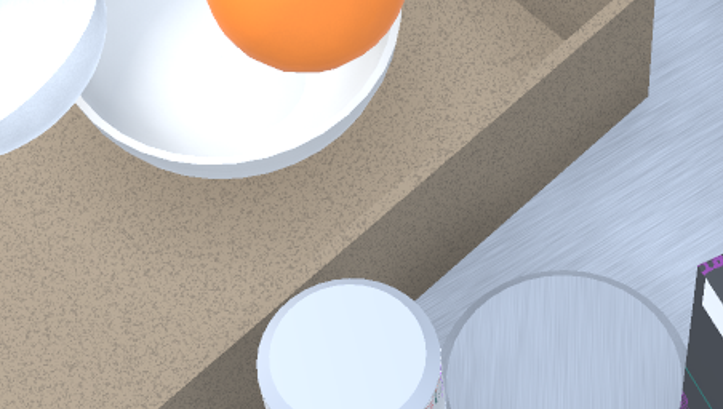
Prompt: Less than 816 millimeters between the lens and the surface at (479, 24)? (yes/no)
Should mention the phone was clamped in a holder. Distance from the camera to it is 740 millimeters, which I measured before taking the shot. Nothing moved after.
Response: Yes.

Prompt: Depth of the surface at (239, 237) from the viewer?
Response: Approx. 708 millimeters.

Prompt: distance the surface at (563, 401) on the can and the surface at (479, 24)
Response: Approx. 154 millimeters.

